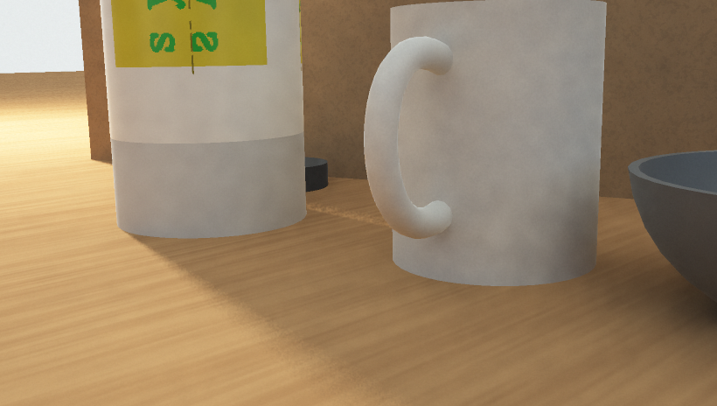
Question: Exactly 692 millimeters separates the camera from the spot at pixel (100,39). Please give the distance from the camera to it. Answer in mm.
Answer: 692

